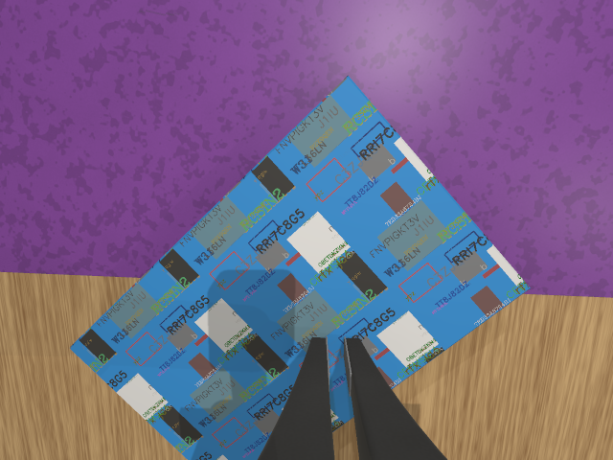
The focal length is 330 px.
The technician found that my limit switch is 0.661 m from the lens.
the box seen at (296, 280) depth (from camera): 0.143 m
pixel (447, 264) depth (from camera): 0.137 m
